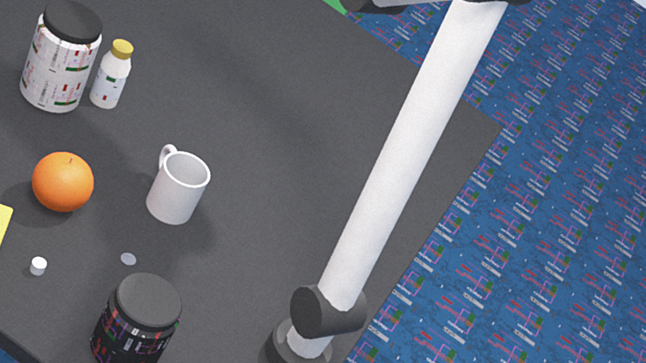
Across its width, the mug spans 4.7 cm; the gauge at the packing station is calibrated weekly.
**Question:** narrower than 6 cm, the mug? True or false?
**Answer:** True

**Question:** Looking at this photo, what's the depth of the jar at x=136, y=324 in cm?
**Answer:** It's 80.8 cm away.

